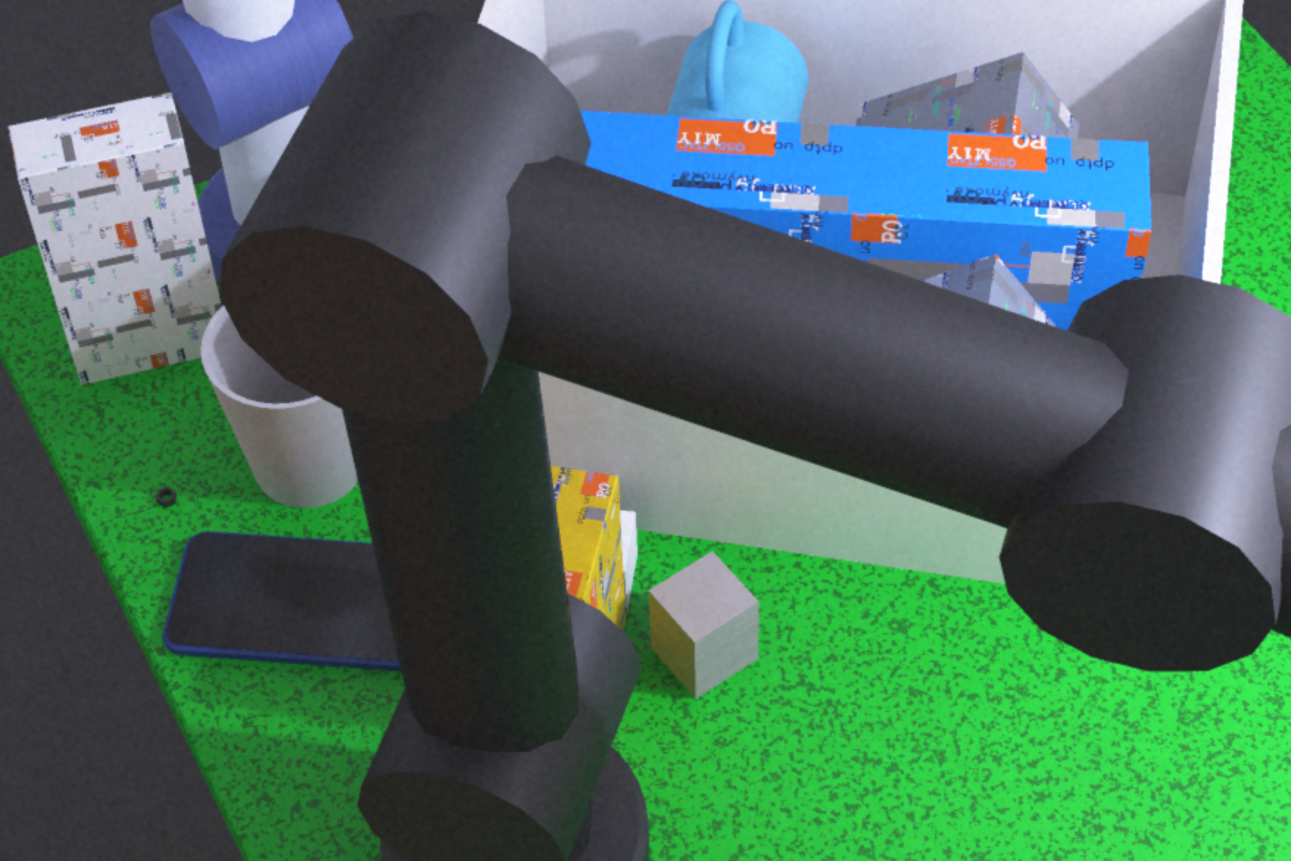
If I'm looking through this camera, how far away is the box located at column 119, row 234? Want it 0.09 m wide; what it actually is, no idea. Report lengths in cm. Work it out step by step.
True size ≈ 8.4 cm
Endpoints: (42, 256), (201, 219)
Size in the image = √((201 − 42)² + (256 − 219)²) = 163 px
Focal length ≈ 2610 px
Depth = focal length × true size ÷ size in the image = 2610 × 8.4 ÷ 163 = 134.5 cm
